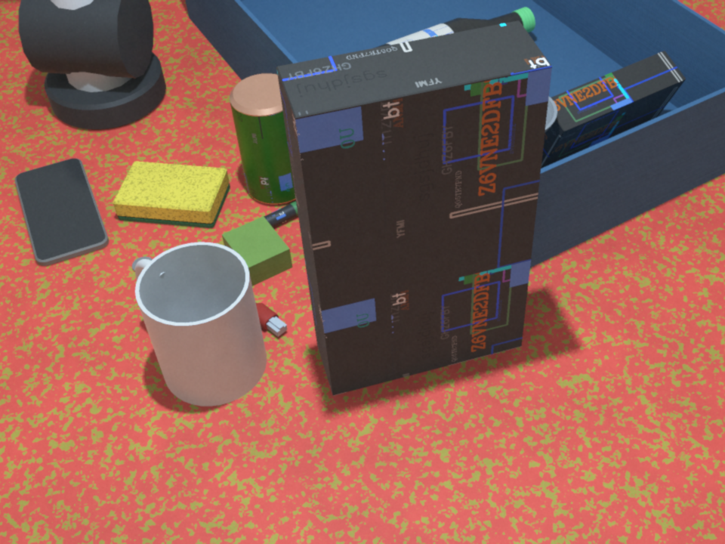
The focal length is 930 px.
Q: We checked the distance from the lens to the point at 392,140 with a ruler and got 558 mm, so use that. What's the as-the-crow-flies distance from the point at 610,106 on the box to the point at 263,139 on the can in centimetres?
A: About 30.9 cm.
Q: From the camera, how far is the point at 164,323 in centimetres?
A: About 65.6 cm.
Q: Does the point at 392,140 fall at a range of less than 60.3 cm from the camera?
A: Yes.
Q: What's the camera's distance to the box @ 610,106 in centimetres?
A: About 82.3 cm.
